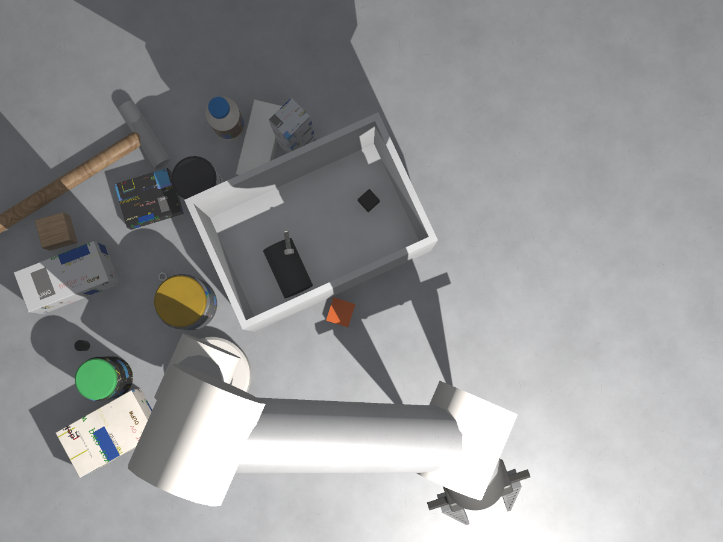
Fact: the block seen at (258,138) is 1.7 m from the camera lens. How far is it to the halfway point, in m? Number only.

0.85

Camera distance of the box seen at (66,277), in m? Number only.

1.64

